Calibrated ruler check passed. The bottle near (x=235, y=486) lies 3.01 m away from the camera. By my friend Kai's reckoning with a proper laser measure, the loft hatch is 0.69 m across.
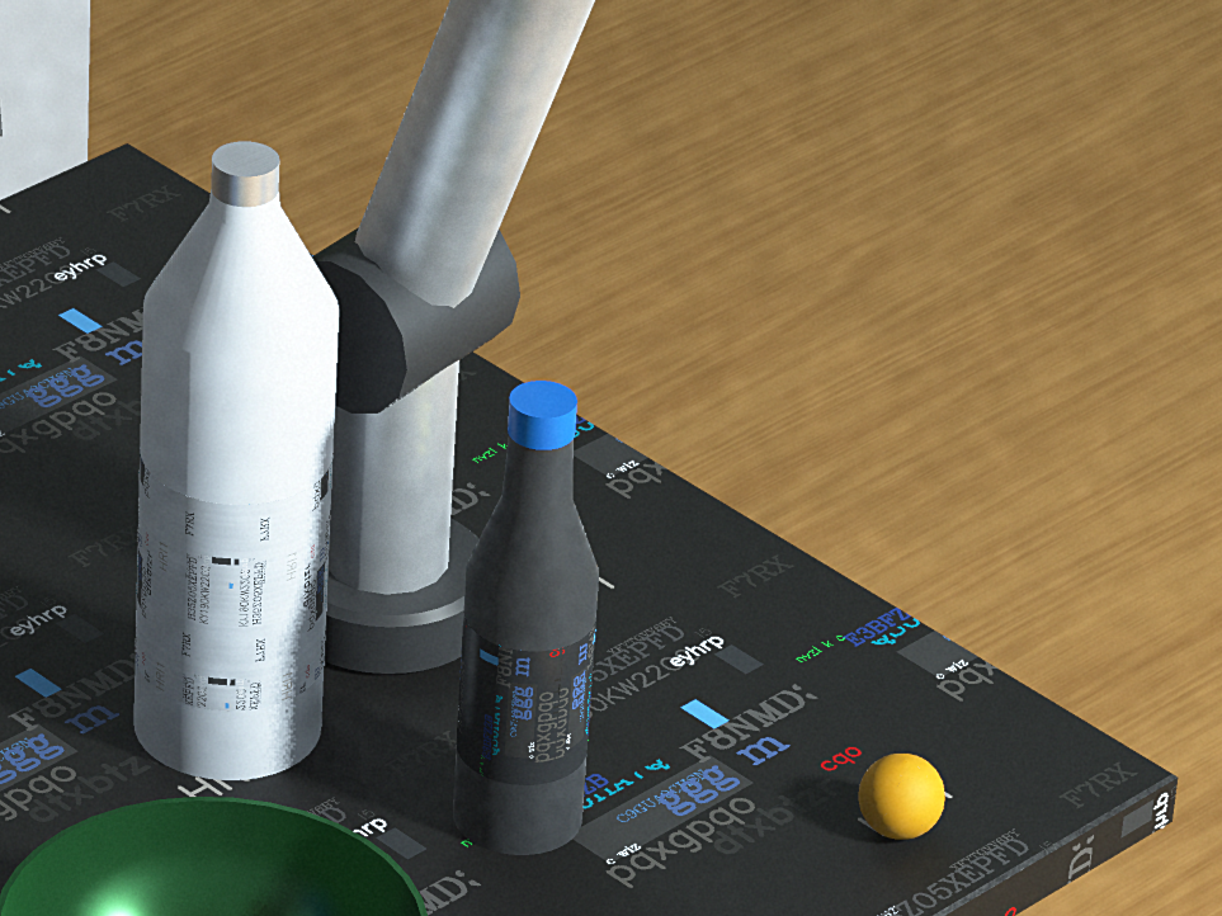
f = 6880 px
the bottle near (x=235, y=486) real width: 0.08 m.
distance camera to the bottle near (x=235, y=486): 3.01 m.
